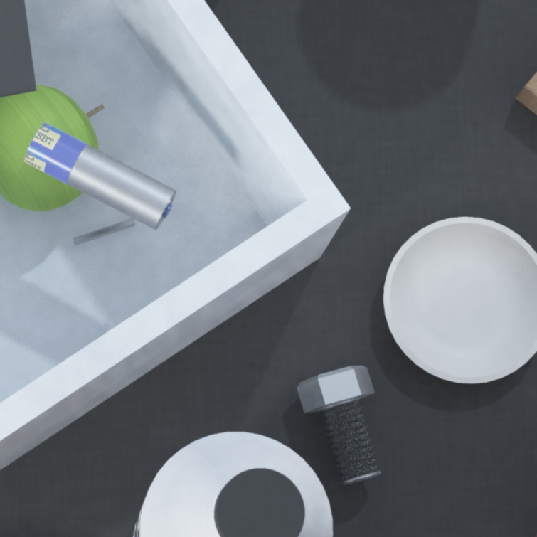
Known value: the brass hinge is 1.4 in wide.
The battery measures 0.8 in across.
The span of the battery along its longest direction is 2.8 in.
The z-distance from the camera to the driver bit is 38.6 in.
